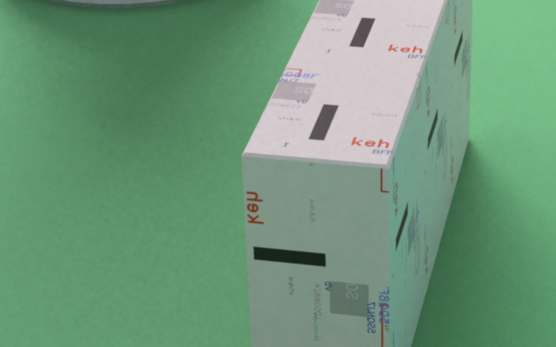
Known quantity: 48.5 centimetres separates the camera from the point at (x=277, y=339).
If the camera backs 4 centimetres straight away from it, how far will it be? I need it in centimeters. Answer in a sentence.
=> That would be 52.5 centimetres.
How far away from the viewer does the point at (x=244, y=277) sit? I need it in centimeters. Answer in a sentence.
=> It's 56 centimetres away.
